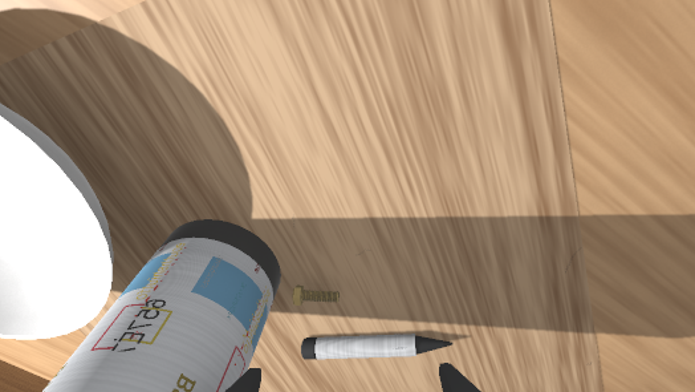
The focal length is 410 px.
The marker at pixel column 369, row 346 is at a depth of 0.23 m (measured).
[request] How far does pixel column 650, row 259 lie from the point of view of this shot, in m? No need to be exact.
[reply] 0.19 m
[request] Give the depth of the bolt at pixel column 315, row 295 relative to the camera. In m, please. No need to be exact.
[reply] 0.22 m
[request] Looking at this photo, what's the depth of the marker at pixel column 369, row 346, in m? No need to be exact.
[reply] 0.23 m
